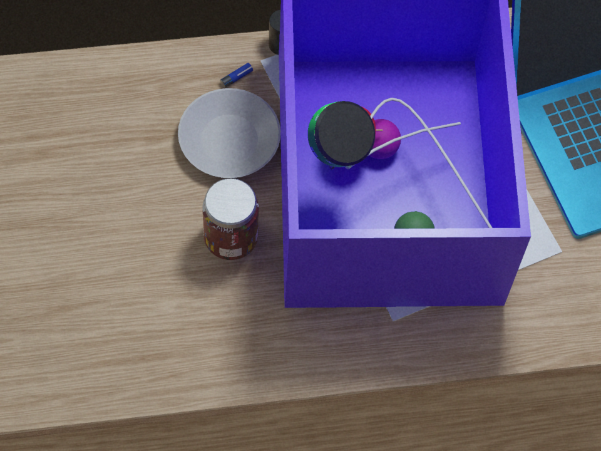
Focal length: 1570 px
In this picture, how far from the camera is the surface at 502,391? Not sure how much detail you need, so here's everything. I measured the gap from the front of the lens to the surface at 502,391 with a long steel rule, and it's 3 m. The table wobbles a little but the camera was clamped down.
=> 3 m, as you mentioned.
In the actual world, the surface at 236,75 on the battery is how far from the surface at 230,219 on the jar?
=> Straight line: 0.29 m.
